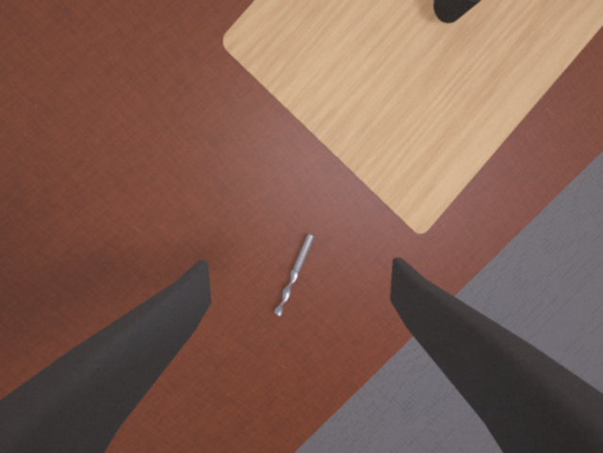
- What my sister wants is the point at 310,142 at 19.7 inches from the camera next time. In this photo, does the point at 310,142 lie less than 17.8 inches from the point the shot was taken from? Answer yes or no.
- Yes.
